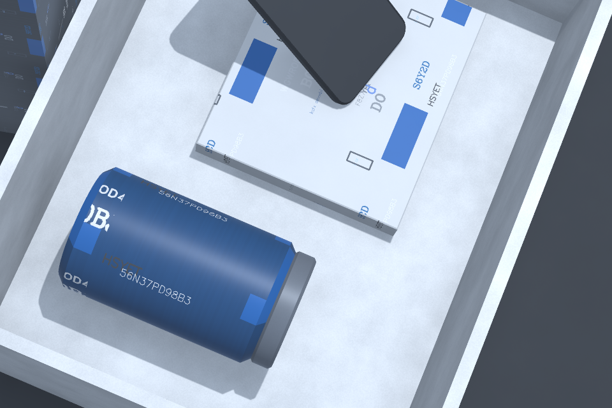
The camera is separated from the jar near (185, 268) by 999 mm.
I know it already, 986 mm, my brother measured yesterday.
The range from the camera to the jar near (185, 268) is 986 mm.
